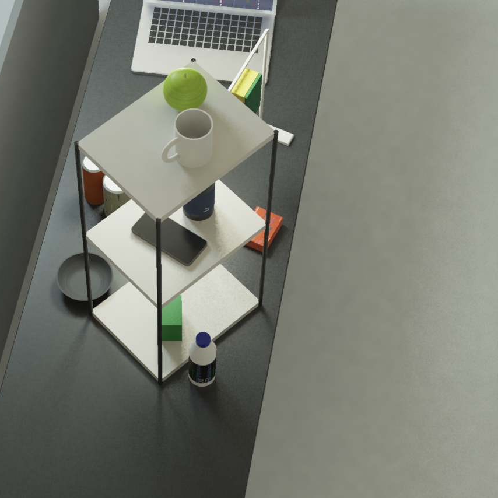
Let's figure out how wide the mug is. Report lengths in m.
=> 0.07 m.
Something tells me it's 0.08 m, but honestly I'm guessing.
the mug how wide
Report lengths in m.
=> 0.07 m.
